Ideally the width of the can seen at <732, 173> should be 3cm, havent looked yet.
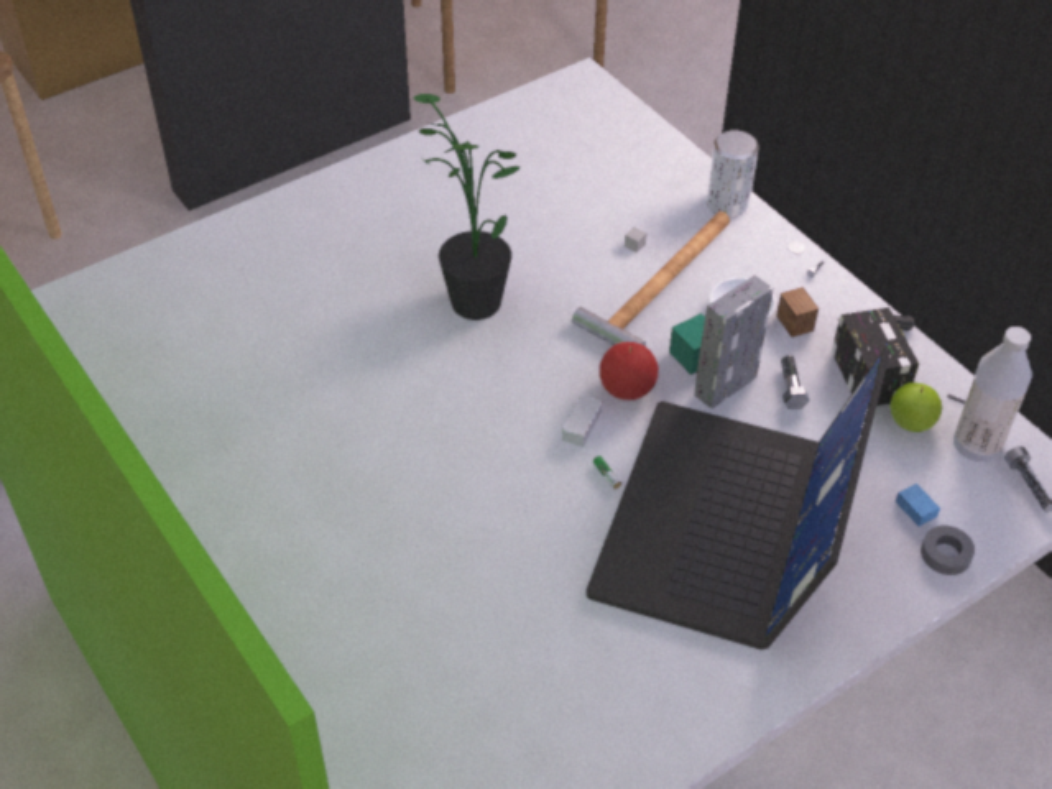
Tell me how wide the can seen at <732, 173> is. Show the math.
Distance from the camera ≈ 218.9 cm
Edge pixels: (711, 170), (751, 177)
Size in the image = sqrt((751 - 711)^2 + (177 - 170)^2) = 41 px
Focal length ≈ 1470 px
Physical size = distance from the camera * size in the image / focal length = 218.9 * 41 / 1470 = 6.1 cm
